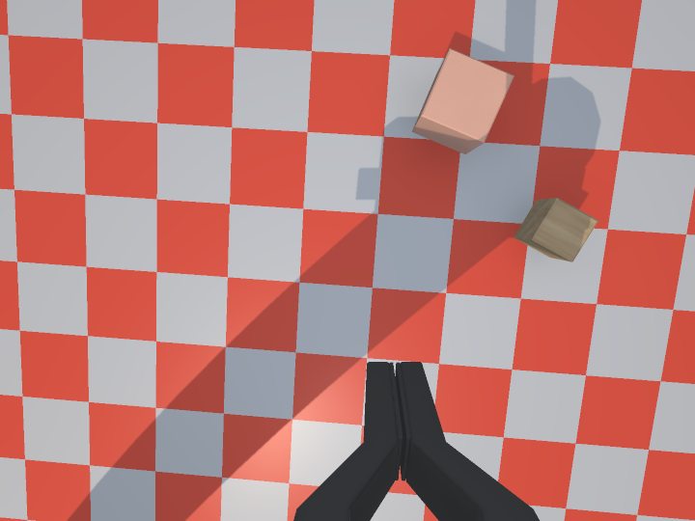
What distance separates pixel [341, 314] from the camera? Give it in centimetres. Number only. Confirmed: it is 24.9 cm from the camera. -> 24.9
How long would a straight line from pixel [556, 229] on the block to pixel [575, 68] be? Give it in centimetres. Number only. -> 10.5
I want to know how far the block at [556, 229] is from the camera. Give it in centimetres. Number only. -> 21
